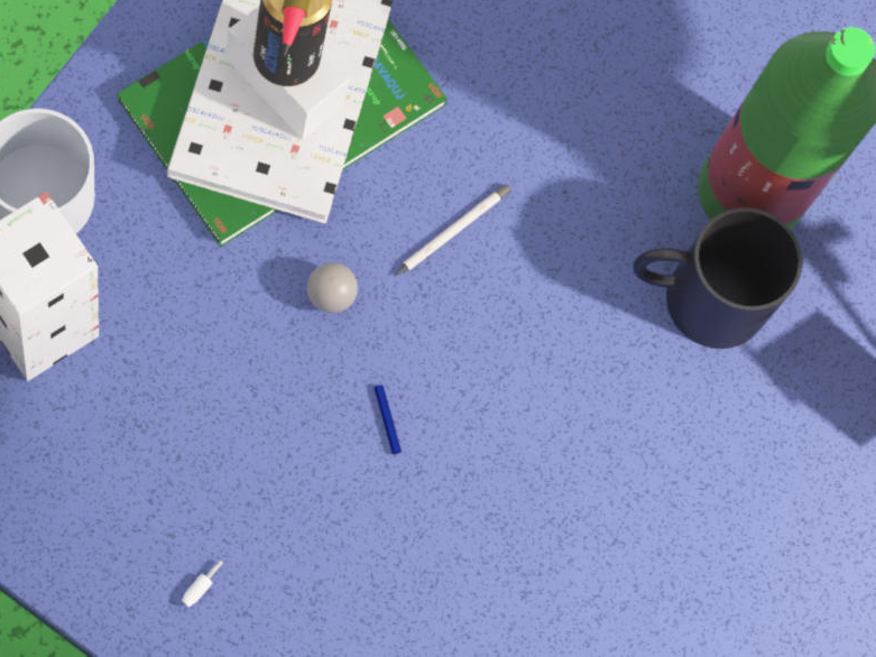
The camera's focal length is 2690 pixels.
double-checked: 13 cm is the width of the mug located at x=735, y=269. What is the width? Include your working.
True span = 13.0 cm (given)
No estimate is needed, so the answer is 13.0 cm.
